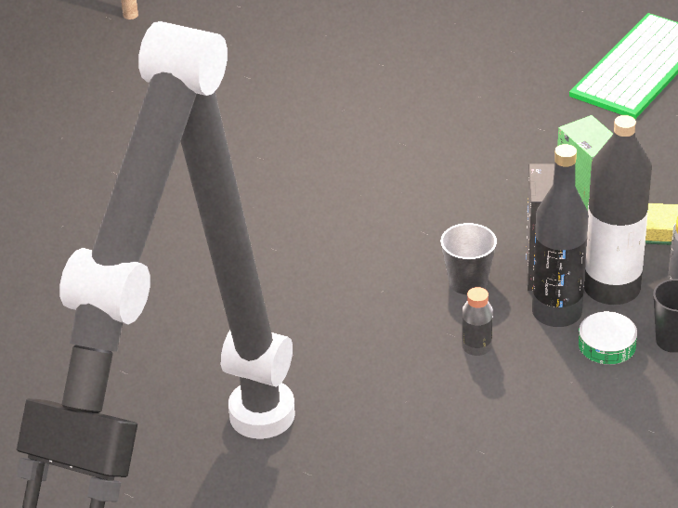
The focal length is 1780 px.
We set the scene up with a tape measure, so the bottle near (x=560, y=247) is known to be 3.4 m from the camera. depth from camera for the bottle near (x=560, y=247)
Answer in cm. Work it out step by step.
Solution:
Depth: about 340.0 cm (given)
Answer: 340.0 cm
